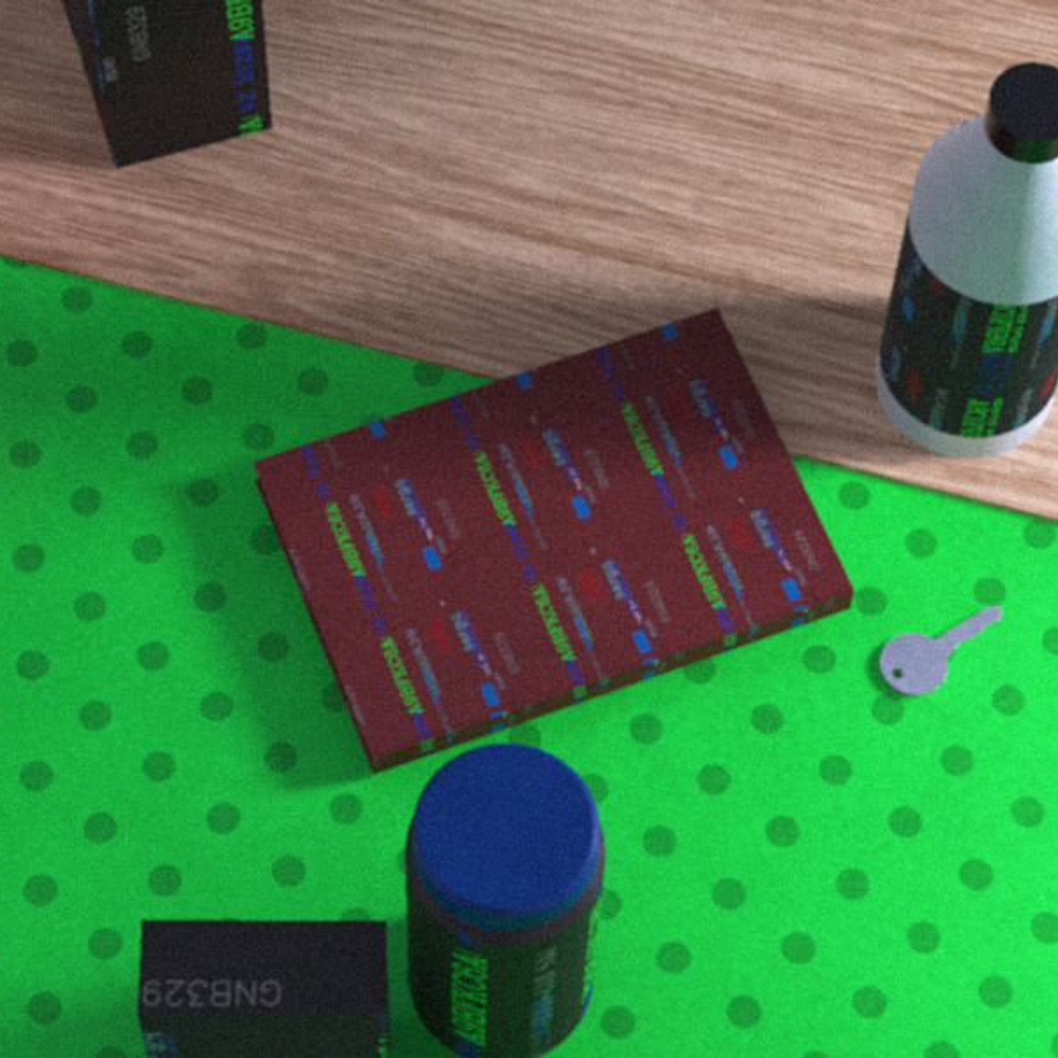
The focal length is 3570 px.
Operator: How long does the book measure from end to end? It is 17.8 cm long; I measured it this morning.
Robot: It's 17.8 cm, as stated.
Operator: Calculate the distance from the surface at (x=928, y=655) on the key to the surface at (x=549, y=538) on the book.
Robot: I get 13.7 cm.
